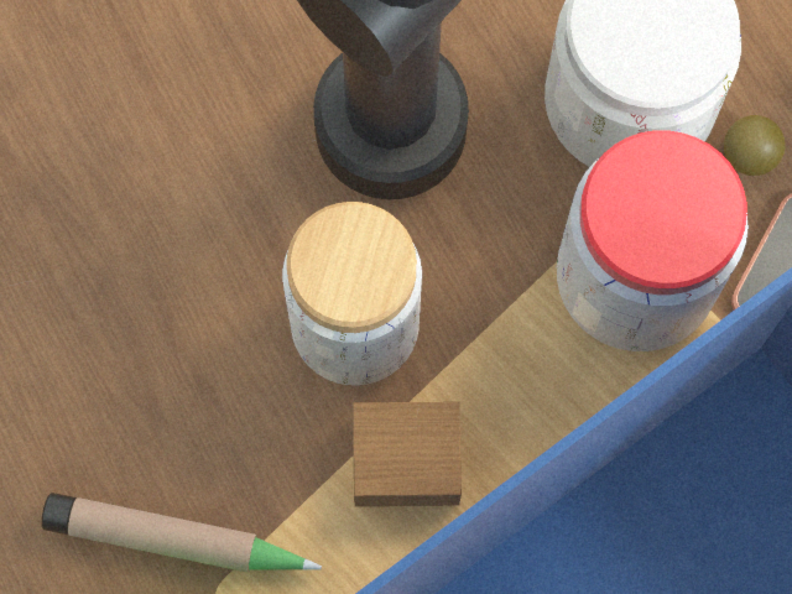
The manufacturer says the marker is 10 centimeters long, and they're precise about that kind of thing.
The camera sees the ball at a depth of 79.2 centimeters.
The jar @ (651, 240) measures 5.8 centimeters across.
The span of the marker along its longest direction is 10 centimeters.
